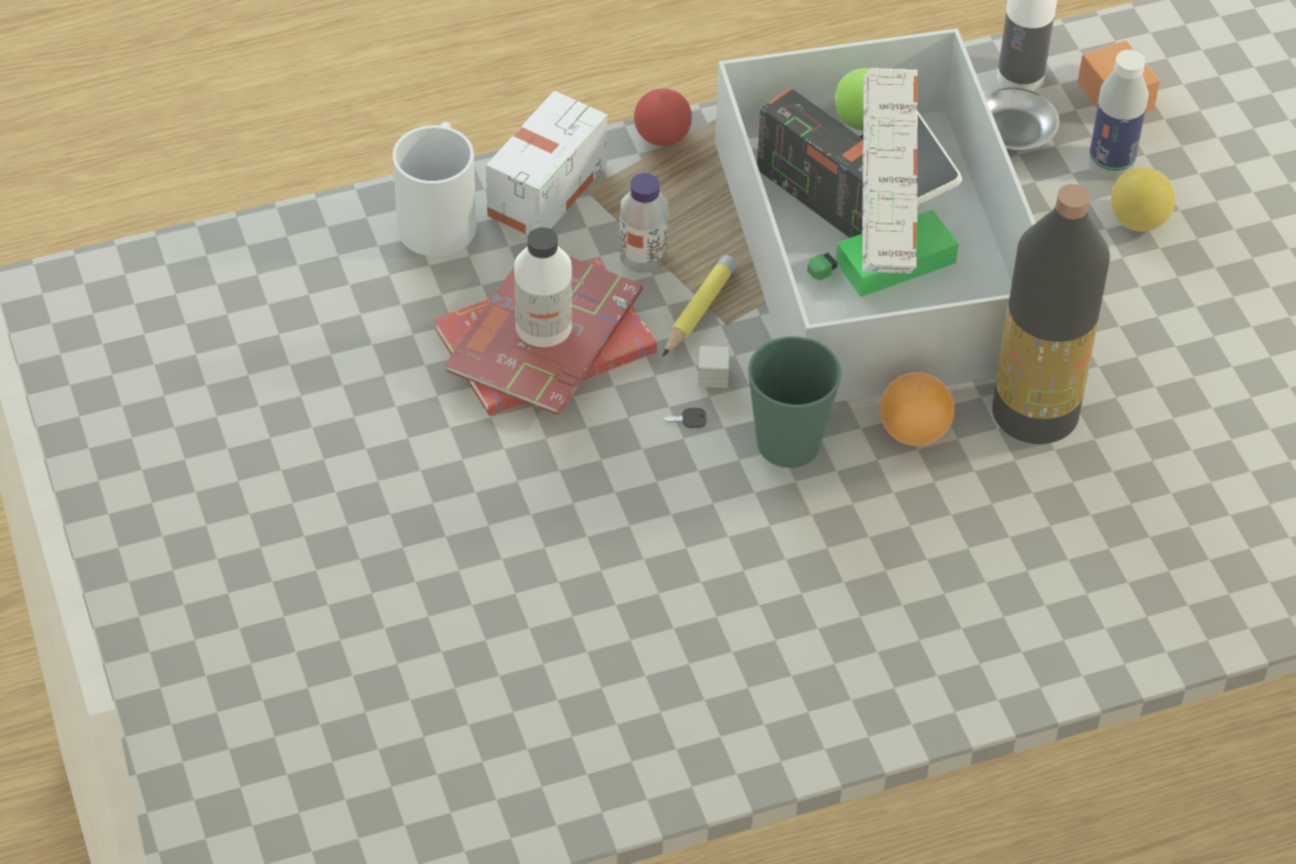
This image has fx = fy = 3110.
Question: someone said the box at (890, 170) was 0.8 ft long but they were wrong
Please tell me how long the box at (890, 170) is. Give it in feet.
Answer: roughly 0.7 ft

